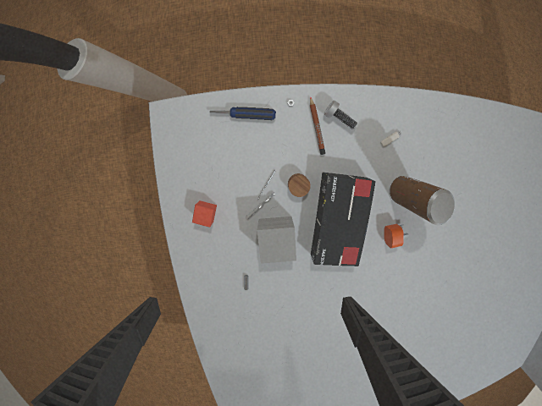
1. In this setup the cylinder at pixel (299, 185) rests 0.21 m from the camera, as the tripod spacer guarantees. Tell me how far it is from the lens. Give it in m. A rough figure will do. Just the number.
0.21
